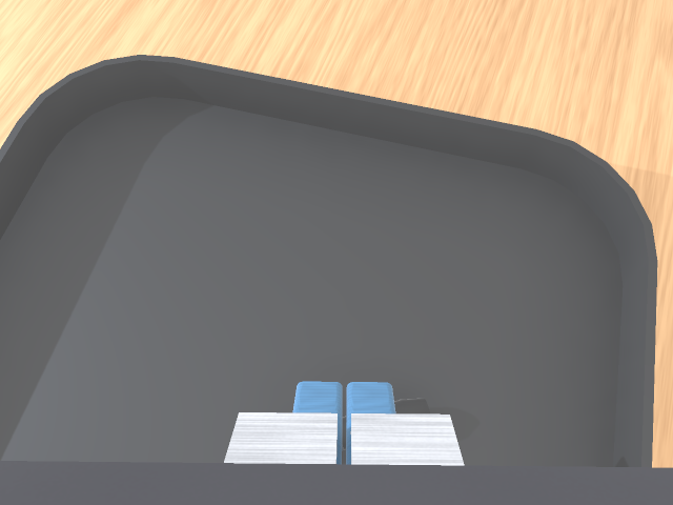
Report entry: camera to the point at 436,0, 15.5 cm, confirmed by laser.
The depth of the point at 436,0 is 15.5 cm.
